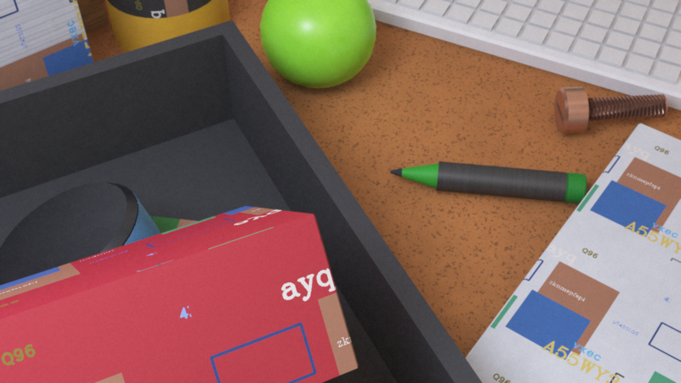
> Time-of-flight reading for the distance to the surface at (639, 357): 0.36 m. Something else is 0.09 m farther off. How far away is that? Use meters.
0.45 m.
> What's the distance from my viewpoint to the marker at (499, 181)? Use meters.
About 0.426 m.
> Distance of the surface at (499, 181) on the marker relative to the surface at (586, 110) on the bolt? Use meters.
About 0.062 m.
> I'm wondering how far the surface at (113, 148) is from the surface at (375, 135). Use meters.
About 0.13 m.
